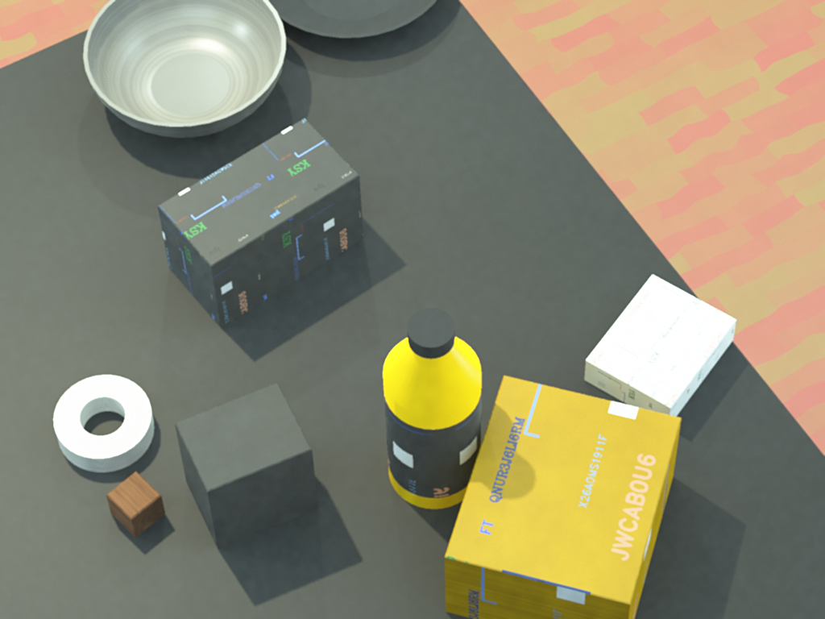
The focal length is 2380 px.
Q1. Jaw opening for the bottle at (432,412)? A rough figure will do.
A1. about 6 cm

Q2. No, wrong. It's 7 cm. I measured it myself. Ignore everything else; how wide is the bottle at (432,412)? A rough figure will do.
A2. 7 cm

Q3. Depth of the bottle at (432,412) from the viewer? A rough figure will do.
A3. about 172 cm

